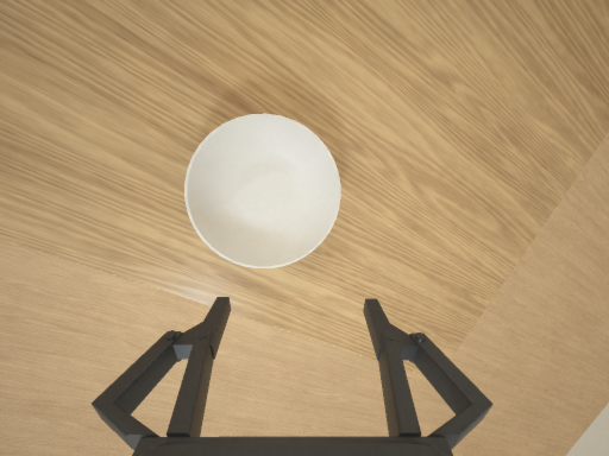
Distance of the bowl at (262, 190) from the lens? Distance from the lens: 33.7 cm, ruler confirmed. 33.7 cm.
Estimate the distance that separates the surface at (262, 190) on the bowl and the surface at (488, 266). 46 cm.
